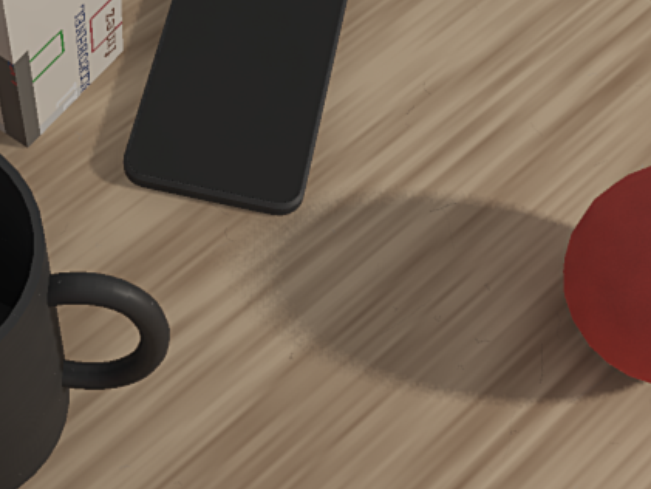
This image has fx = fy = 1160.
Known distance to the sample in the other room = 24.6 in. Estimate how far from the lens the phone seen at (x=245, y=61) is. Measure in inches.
19.5
